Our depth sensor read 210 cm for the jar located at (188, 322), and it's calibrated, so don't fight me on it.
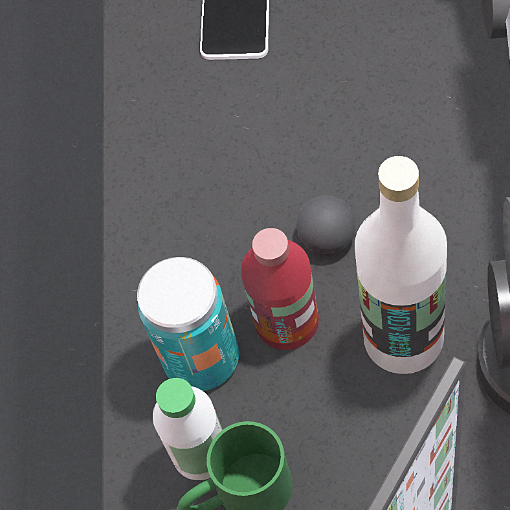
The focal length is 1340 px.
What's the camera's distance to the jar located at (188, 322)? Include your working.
Depth ≈ 210.0 cm (as stated)
So the depth is 210.0 cm.
